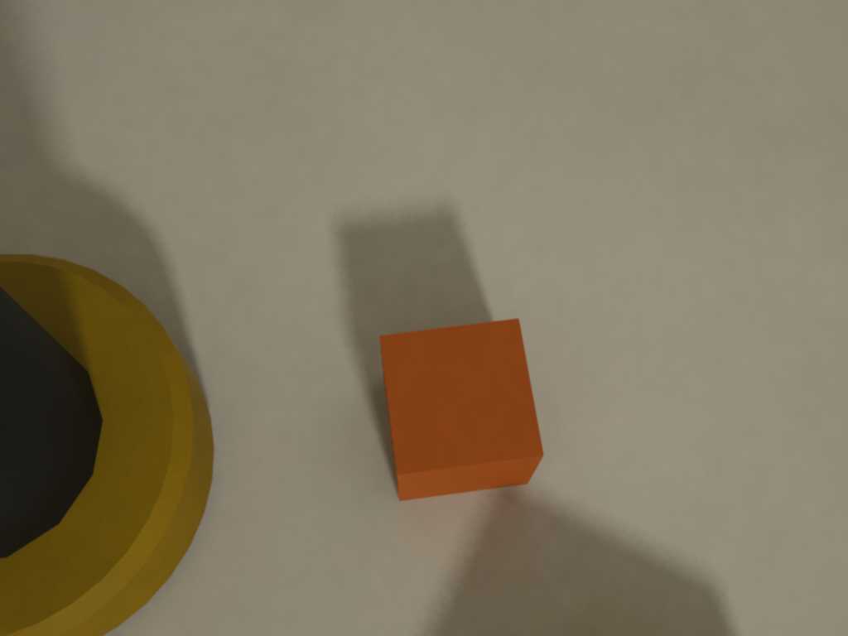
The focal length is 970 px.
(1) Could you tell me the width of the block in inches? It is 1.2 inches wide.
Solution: 1.2 inches
